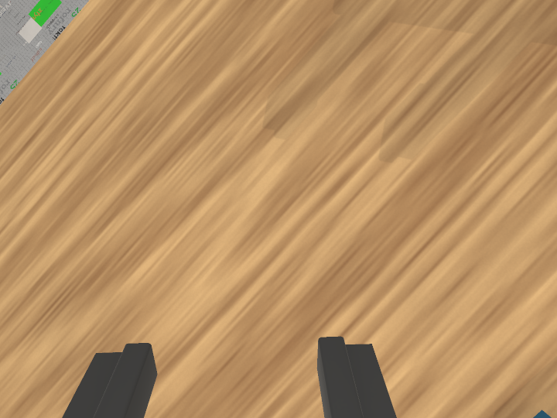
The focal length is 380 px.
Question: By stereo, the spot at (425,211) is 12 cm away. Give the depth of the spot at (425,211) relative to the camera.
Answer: It's 12 cm, as stated.

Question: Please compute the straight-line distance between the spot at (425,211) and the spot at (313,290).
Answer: 4.4 cm

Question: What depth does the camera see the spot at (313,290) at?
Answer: The camera is 12.4 cm from the spot at (313,290).

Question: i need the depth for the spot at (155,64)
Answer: The camera is 14.8 cm from the spot at (155,64).

